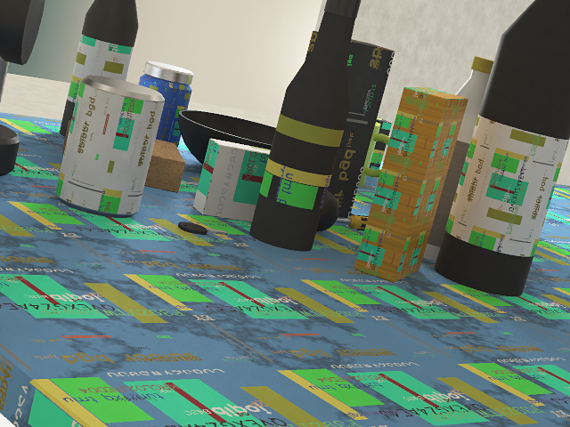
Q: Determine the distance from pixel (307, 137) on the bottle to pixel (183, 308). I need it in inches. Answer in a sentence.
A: As the crow flies, pixel (307, 137) on the bottle to pixel (183, 308) is 11.5 inches.
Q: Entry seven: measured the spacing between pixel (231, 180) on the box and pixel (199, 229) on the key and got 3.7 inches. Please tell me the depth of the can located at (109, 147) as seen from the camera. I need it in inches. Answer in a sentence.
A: The z-distance from the camera to the can located at (109, 147) is 40.9 inches.
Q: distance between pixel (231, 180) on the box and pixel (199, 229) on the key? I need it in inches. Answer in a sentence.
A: As the crow flies, pixel (231, 180) on the box to pixel (199, 229) on the key is 3.7 inches.
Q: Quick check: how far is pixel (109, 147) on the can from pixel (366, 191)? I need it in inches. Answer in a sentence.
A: Measured in 3D, the distance from pixel (109, 147) on the can to pixel (366, 191) is 22.4 inches.
